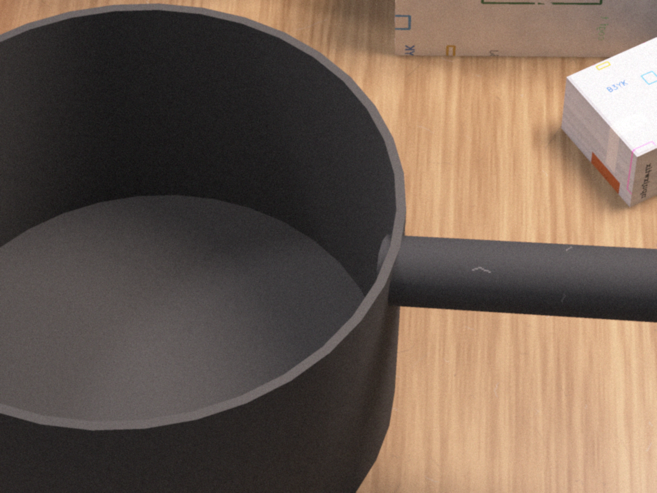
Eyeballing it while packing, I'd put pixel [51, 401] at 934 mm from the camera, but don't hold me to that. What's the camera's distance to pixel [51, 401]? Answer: 724 mm
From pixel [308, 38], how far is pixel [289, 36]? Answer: 133 mm
